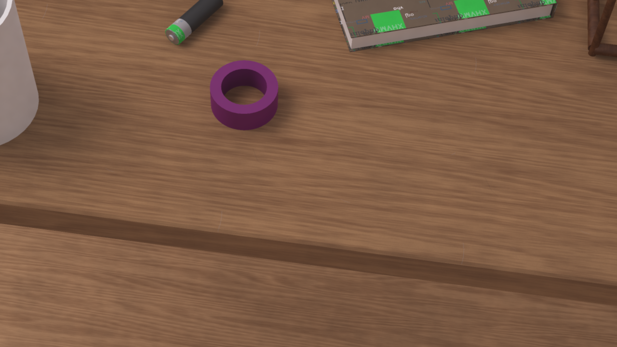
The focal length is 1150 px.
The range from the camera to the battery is 33in.
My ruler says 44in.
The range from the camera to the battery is 44in.
